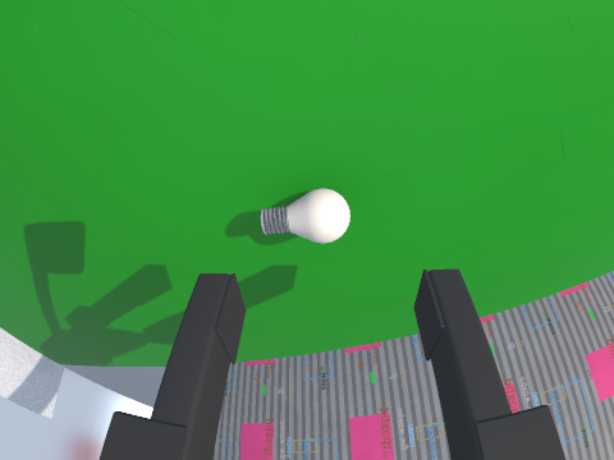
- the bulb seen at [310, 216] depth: 0.129 metres.
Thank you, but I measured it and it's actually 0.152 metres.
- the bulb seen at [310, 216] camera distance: 0.152 metres.
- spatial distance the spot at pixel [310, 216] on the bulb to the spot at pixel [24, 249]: 0.266 metres.
